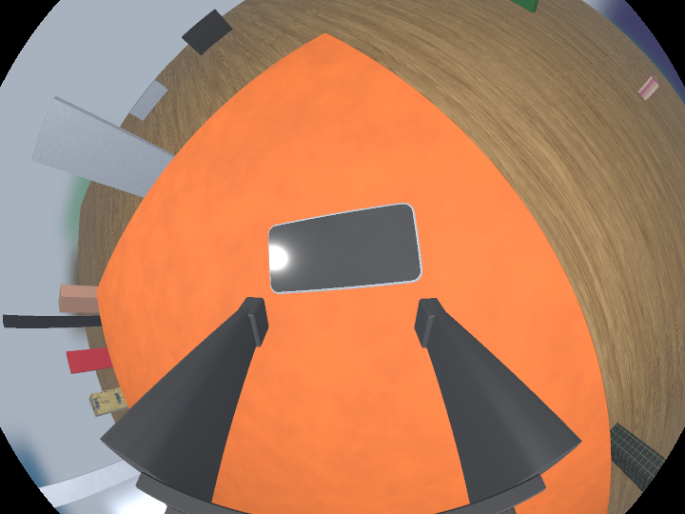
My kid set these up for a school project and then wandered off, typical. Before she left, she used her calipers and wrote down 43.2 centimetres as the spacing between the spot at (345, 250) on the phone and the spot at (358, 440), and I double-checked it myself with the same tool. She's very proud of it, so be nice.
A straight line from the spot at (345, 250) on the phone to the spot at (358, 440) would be 43.2 centimetres long.
